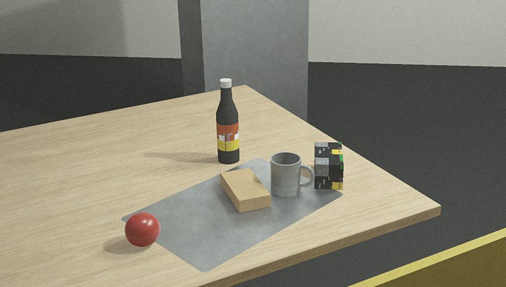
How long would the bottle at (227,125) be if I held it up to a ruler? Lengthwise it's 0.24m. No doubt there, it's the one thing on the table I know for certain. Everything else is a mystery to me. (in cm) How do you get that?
True span ≈ 24.0 cm (as stated)
Answer: 24.0 cm
